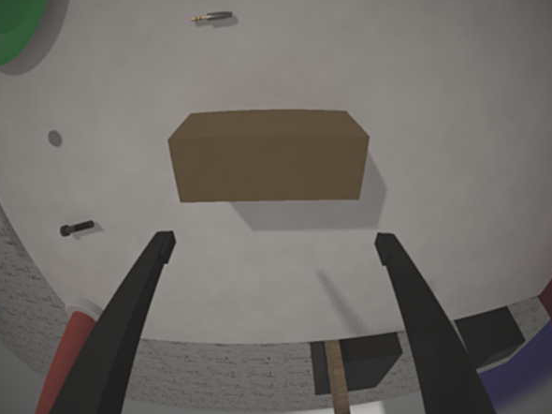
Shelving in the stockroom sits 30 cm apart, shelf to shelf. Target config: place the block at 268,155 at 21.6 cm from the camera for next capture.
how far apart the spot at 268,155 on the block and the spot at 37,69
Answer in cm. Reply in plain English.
Just about 26.5 cm.
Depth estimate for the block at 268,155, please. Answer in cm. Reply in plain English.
Somewhere near 19.2 cm.
